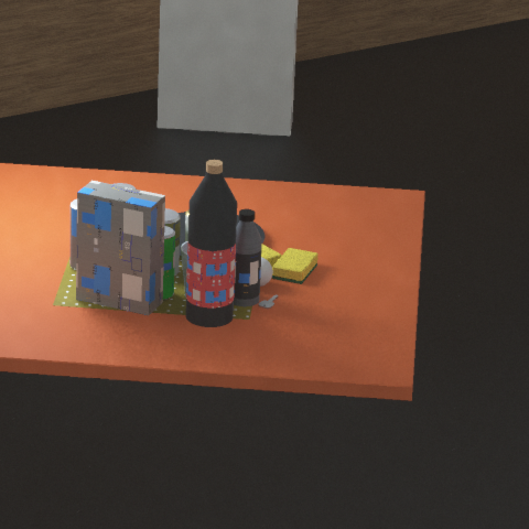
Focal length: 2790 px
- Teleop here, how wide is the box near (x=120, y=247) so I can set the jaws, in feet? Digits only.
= 0.5
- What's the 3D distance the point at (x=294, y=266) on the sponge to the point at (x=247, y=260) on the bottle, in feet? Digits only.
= 0.6
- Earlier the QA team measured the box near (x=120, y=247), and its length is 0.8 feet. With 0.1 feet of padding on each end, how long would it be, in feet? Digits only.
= 1
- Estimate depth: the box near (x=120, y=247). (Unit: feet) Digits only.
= 17.9
